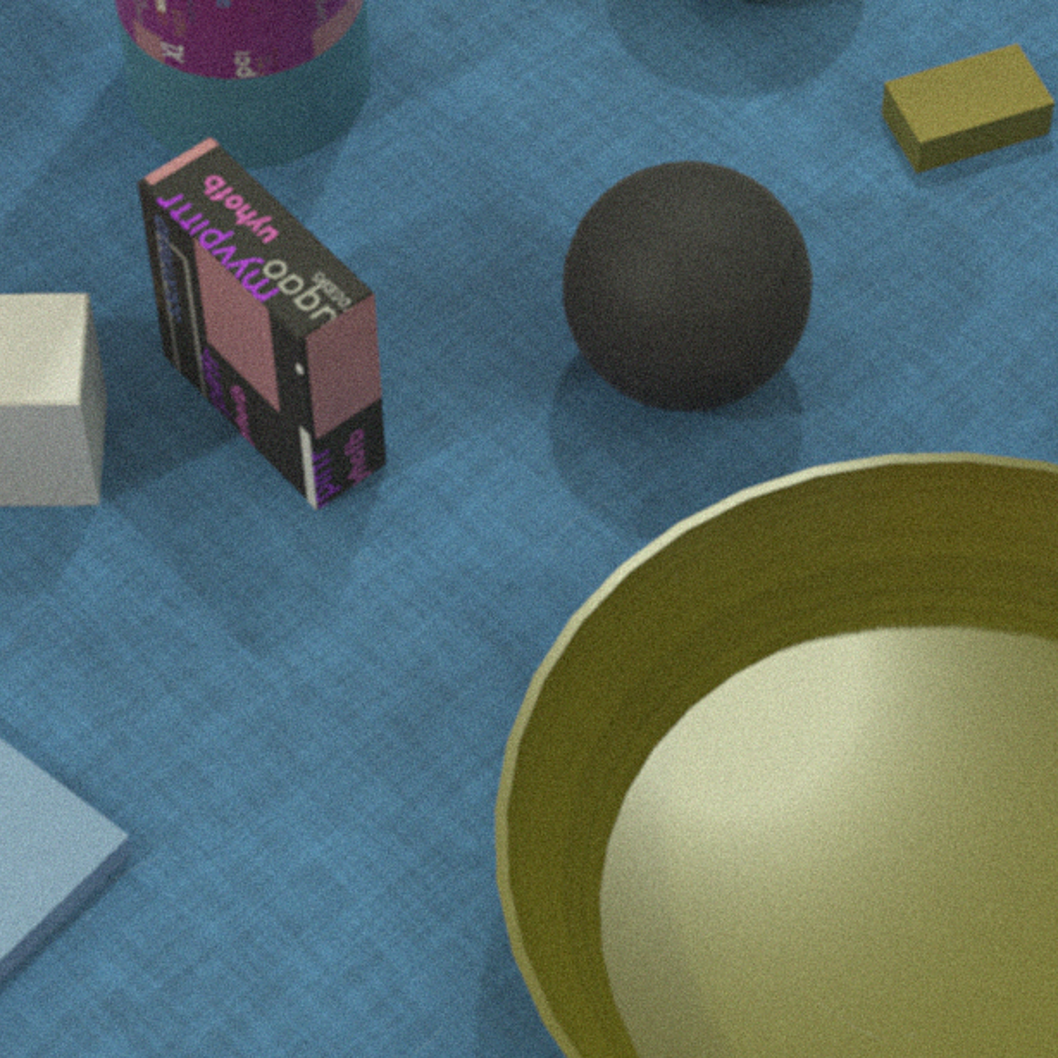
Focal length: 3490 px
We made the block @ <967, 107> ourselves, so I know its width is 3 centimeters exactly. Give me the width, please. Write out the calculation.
True span = 3.0 cm (given)
So the width is 3.0 cm.
